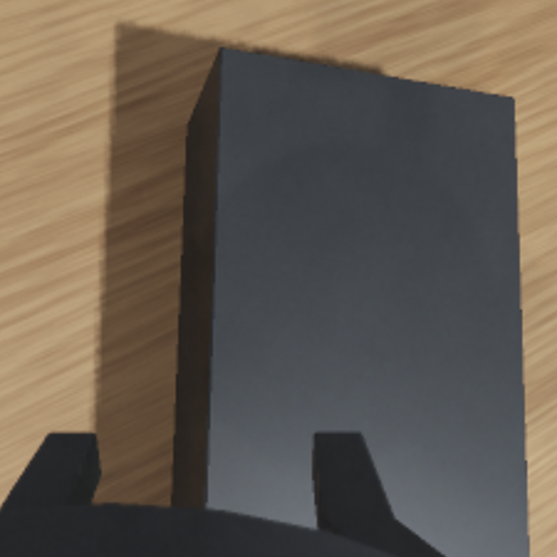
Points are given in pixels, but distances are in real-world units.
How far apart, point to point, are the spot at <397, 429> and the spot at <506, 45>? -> 233 mm
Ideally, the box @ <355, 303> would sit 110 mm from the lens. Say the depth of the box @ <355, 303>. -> 242 mm
